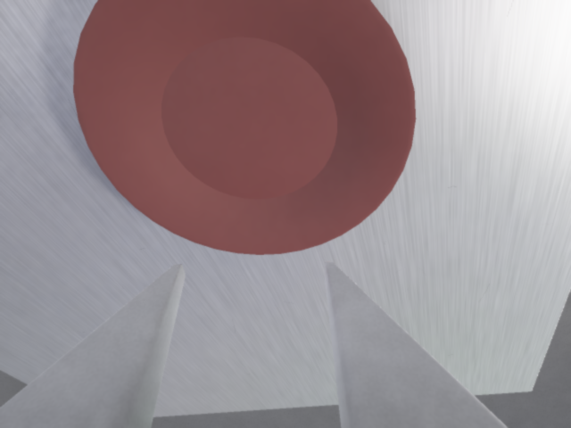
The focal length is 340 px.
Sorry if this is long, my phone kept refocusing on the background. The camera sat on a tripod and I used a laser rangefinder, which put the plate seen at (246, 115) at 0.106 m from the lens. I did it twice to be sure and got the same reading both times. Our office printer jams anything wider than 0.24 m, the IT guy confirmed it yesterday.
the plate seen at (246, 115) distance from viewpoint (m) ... 0.106
